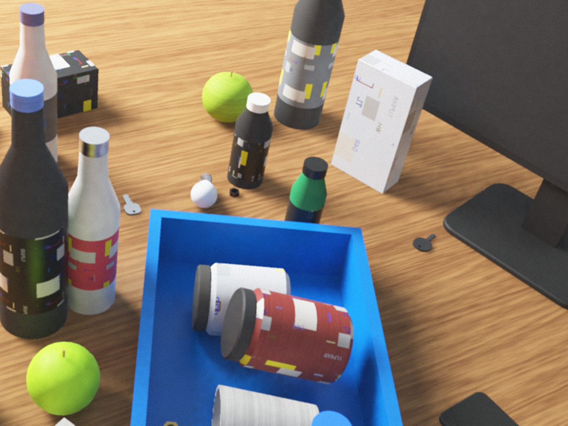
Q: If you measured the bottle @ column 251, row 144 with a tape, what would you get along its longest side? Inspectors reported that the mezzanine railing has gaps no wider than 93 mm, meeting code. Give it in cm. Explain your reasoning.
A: Distance from the camera ≈ 112.7 cm
Edge pixels: (242, 188), (260, 93)
Size in the image = √((260 − 242)² + (188 − 93)²) = 97 px
Focal length ≈ 820 px
Real size = distance from the camera × size in the image ÷ focal length = 112.7 × 97 ÷ 820 = 13.3 cm
